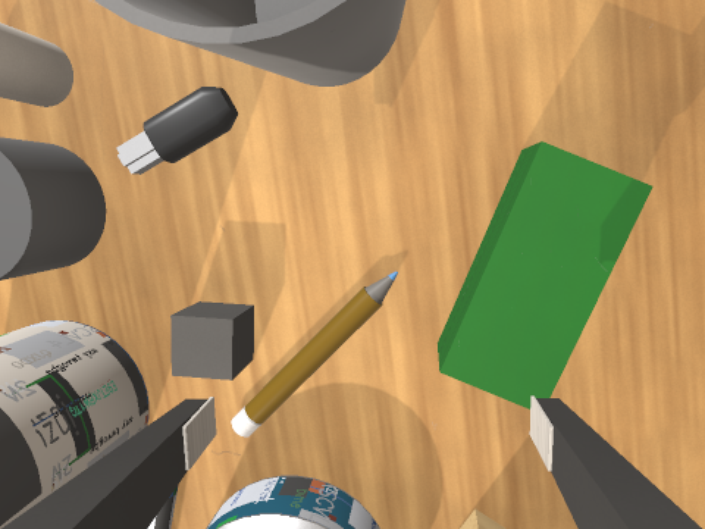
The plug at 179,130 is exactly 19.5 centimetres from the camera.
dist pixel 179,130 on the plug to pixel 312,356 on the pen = 10.2 centimetres
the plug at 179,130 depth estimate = 19.5 centimetres
